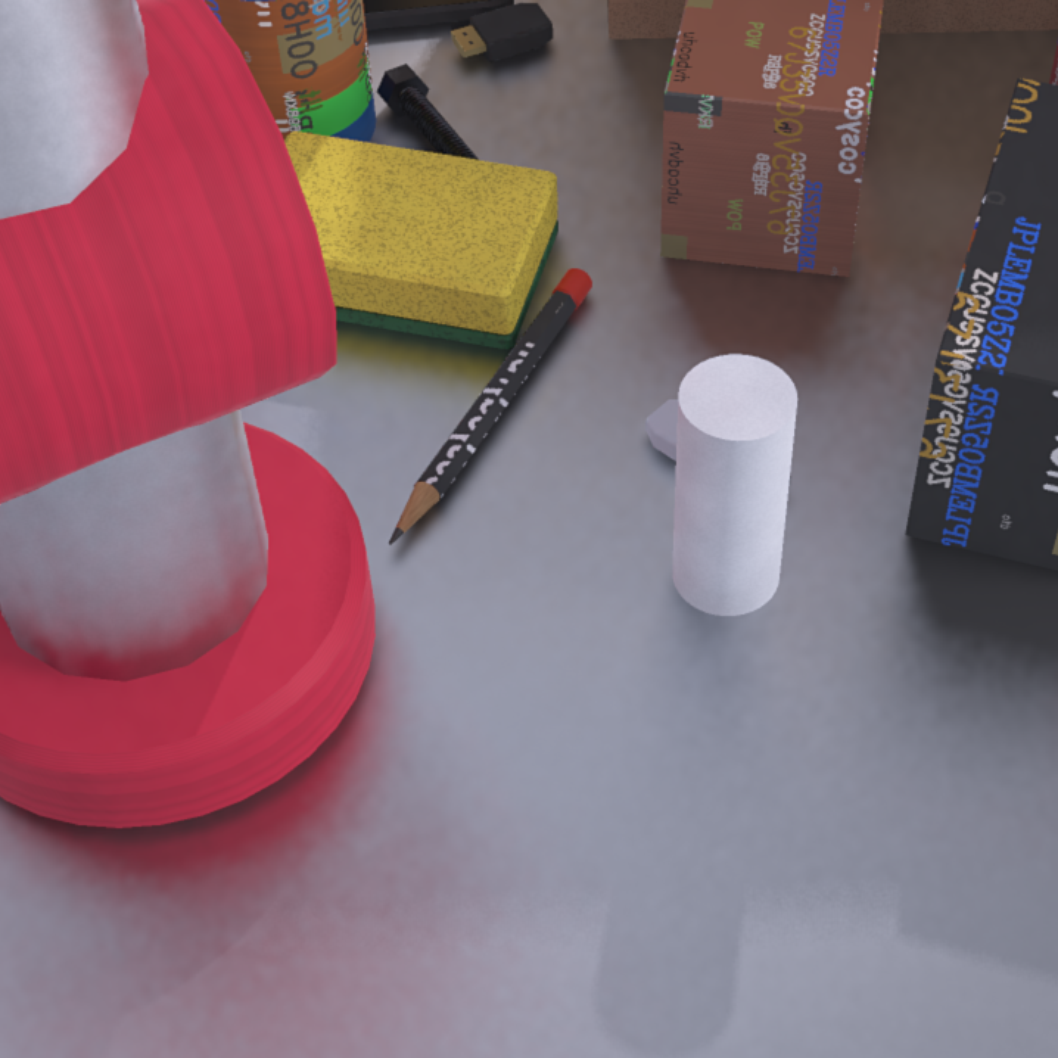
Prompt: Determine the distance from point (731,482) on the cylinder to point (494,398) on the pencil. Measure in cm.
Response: Approx. 11.9 cm

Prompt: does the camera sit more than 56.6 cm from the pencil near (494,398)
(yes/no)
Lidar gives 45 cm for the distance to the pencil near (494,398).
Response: No

